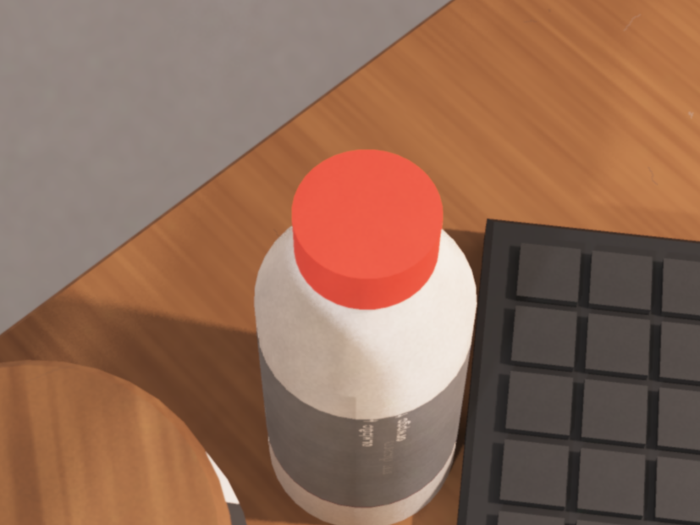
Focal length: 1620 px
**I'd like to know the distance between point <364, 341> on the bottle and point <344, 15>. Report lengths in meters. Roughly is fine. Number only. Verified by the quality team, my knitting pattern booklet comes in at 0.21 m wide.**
1.06

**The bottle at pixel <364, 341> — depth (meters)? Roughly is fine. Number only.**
0.33

